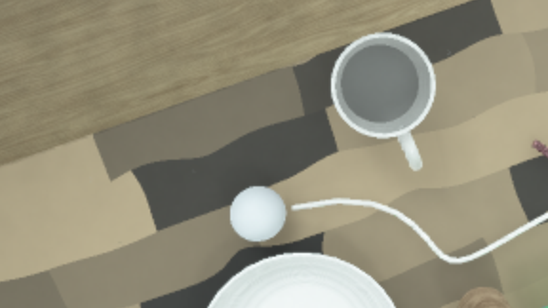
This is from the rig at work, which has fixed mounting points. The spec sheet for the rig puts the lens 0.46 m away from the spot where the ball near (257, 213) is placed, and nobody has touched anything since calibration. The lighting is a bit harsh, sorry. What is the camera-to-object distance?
From what you told me, 0.46 m.
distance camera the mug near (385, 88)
The depth is 0.47 m.
